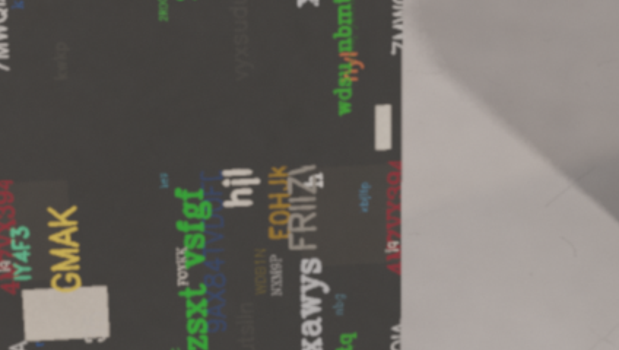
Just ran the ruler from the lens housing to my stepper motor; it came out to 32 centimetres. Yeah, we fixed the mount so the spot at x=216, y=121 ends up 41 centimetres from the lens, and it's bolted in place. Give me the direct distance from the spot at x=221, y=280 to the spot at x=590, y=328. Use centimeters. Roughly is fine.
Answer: Roughly 19 centimetres.
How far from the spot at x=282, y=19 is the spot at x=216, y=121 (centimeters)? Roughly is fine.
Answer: Roughly 2 centimetres.
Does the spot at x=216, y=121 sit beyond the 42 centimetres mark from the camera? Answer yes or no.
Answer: No.
